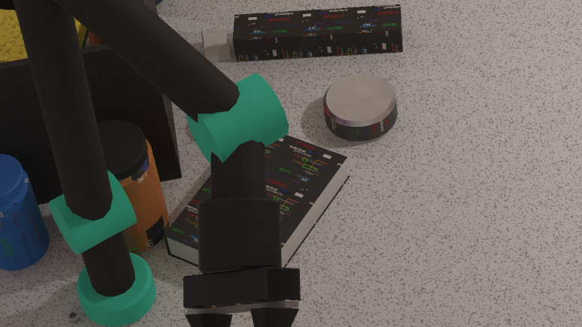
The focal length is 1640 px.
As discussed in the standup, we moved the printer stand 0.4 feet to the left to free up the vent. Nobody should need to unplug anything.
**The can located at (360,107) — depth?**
approx. 6.2 feet

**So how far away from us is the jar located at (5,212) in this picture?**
approx. 5.8 feet

